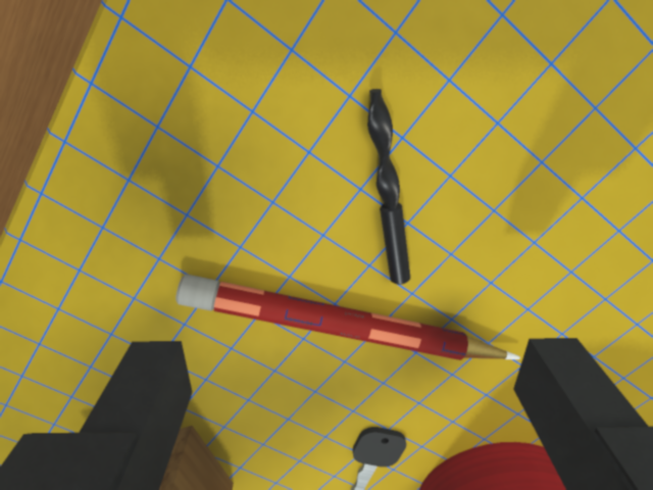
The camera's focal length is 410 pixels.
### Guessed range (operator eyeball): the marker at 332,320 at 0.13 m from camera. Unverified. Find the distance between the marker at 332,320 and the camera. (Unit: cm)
15.7 cm.

